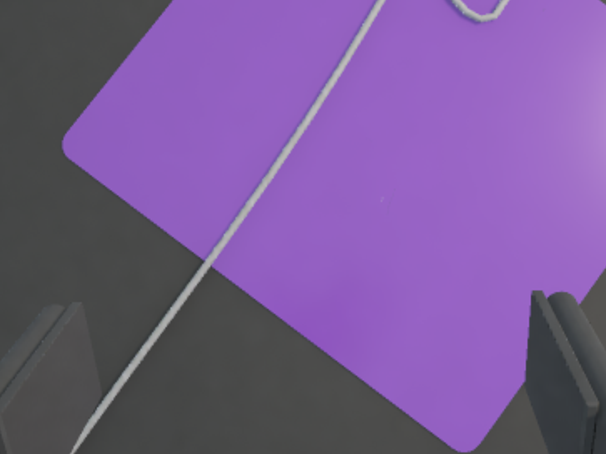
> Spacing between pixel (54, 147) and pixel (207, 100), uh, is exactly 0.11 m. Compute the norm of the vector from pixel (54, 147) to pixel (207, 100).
0.11 m.
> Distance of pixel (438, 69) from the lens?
Around 0.488 m.
